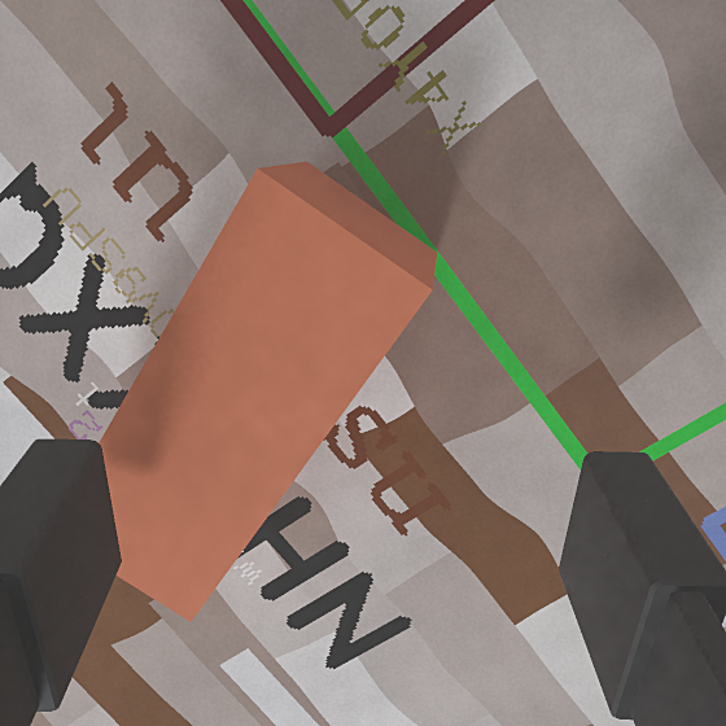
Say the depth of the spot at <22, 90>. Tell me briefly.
Roughly 144 millimetres from the viewpoint.

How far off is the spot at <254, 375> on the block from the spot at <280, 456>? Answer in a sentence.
I get 16 millimetres.

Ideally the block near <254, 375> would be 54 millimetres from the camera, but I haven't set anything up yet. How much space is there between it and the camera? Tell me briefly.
Estimated at 116 millimetres.

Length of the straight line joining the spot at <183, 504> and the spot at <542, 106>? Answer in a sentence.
It comes to 104 millimetres.

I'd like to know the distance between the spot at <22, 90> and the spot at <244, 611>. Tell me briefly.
Estimated: 137 millimetres.

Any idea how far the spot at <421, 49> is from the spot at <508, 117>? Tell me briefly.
Close to 22 millimetres.

